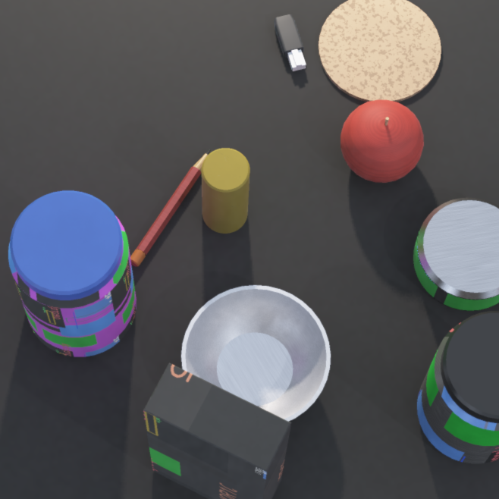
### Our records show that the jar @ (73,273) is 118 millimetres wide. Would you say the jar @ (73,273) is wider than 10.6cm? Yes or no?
yes

